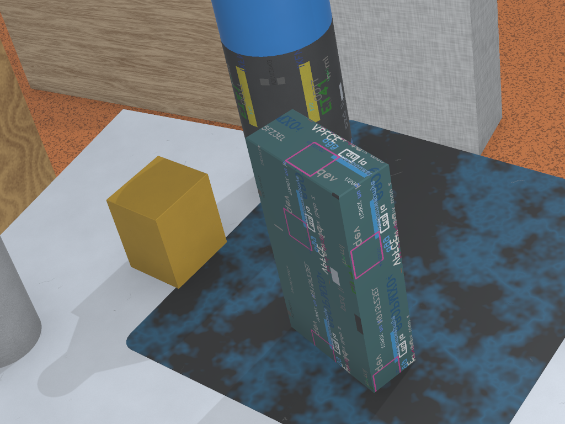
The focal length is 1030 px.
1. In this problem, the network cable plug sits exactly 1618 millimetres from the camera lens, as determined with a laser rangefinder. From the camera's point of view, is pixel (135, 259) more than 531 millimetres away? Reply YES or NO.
YES
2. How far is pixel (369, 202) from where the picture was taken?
612 millimetres
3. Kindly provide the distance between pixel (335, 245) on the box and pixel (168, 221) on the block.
194 millimetres
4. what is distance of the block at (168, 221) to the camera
783 millimetres
